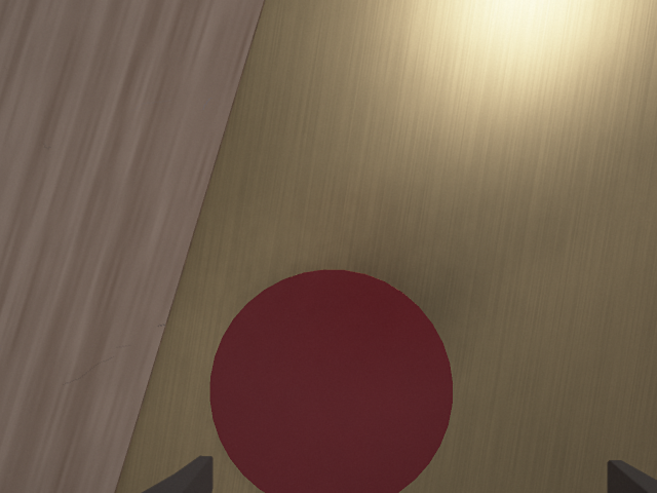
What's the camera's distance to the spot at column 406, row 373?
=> 0.241 metres
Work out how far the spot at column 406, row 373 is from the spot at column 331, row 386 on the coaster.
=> 0.031 metres
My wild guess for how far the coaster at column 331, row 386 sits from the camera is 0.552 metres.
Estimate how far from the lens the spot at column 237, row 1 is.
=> 0.245 metres
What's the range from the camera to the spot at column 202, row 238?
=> 0.249 metres
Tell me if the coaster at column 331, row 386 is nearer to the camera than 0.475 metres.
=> yes
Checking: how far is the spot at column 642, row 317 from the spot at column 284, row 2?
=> 0.198 metres
